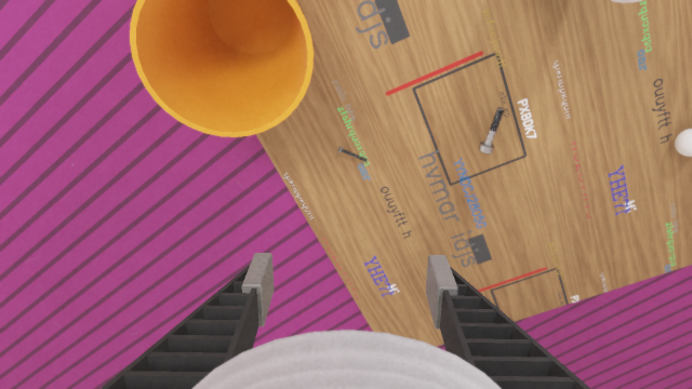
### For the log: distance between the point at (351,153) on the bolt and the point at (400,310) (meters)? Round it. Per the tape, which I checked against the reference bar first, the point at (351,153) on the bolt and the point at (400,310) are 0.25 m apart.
0.25 m

